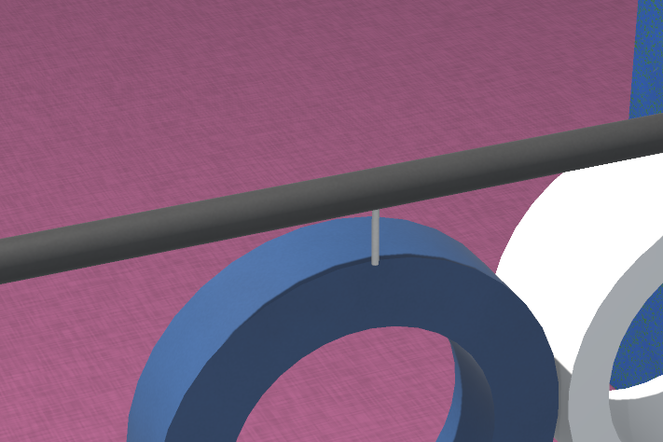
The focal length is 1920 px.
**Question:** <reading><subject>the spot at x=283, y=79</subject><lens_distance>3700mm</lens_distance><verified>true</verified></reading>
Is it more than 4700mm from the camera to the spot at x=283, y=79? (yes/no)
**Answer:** No

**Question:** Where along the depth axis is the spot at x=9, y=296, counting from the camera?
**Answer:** 2962mm from the camera.

